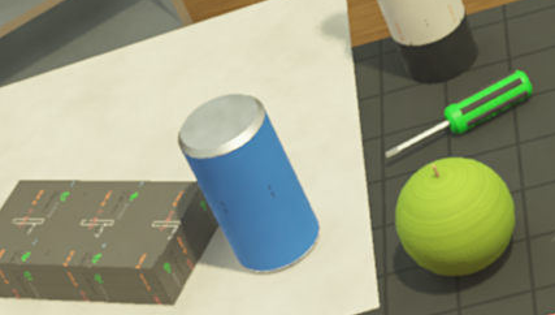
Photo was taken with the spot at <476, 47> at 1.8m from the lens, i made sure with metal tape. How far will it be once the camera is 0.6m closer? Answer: 1.2m
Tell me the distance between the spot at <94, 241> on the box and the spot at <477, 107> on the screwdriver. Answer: 0.35m
